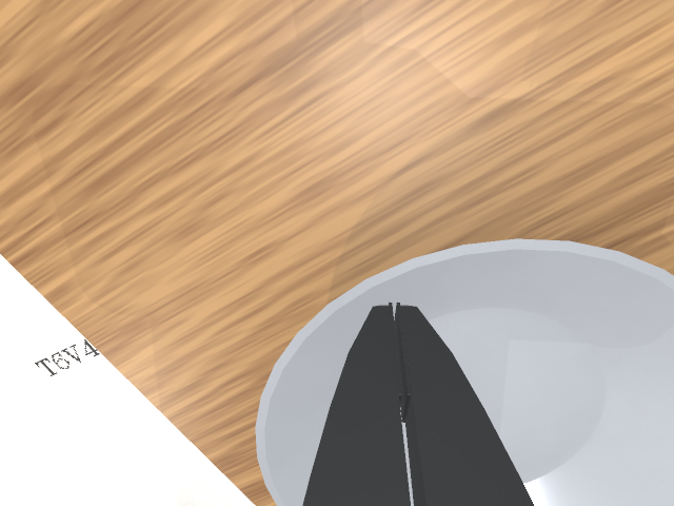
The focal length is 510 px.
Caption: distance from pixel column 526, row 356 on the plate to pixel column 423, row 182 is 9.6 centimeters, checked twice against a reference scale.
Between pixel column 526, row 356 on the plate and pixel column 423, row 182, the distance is 9.6 centimeters.
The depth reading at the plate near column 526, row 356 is 23.3 centimeters.
